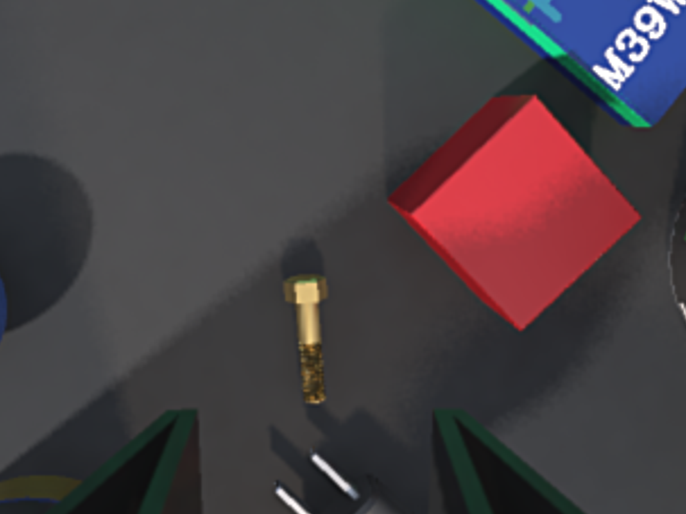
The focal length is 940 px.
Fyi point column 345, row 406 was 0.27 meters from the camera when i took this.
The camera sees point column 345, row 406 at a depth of 0.27 meters.
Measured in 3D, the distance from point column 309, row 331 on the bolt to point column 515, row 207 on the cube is 0.067 meters.
